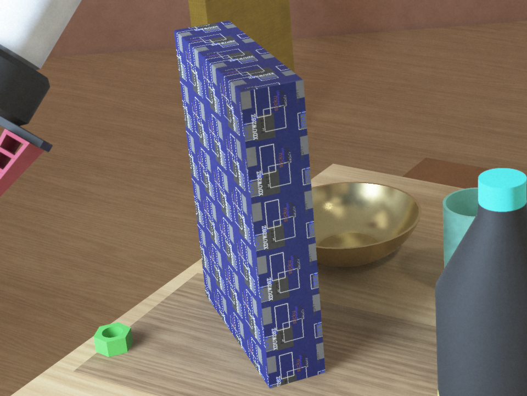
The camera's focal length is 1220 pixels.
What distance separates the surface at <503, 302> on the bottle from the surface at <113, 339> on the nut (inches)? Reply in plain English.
The segment joining the surface at <503, 302> on the bottle and the surface at <113, 339> on the nut has a length of 20.9 inches.
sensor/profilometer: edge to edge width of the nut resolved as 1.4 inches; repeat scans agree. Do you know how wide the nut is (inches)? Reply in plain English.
For the nut, the width is 1.4 inches.
